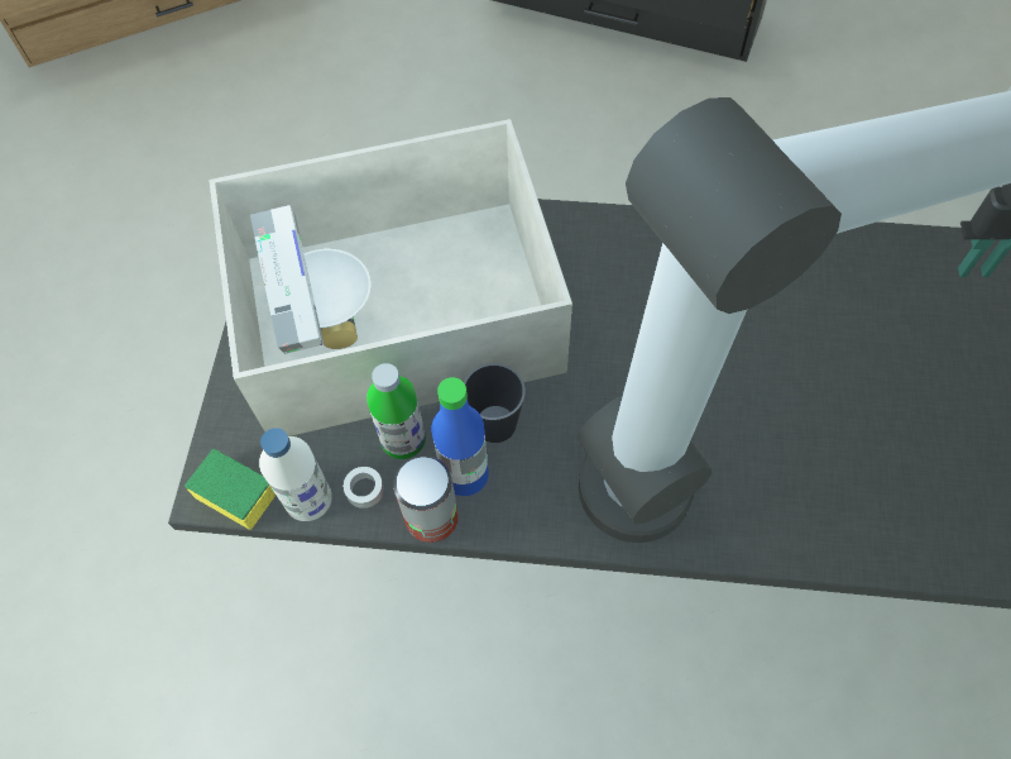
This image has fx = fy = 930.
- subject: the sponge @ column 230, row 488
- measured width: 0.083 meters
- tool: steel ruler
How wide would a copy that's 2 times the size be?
0.166 meters
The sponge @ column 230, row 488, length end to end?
0.134 meters
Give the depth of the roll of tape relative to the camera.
1.616 meters
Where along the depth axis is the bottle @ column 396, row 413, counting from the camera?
1.495 meters
